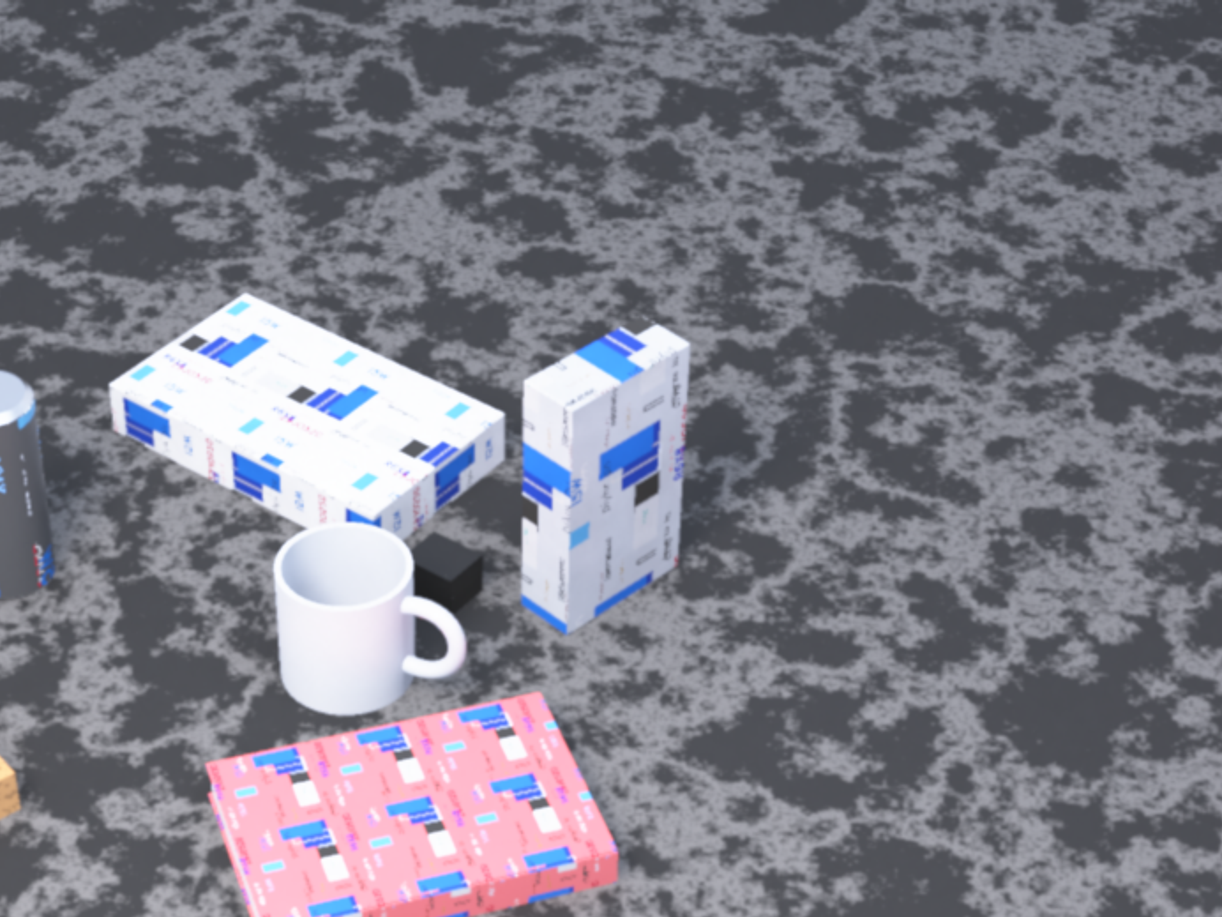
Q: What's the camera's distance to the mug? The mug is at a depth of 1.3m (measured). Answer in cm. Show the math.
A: Depth = 130.0 cm (as stated)
There's nothing to calculate: the depth is 130.0 cm.
